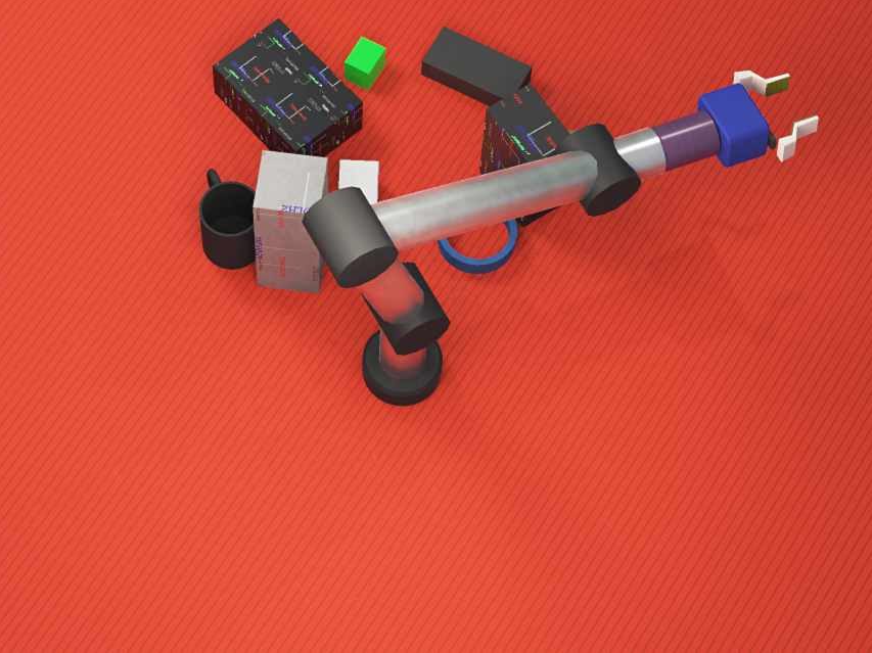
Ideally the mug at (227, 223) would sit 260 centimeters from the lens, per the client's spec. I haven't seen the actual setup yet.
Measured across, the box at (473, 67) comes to 6 centimeters.
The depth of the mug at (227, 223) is 296 centimeters.
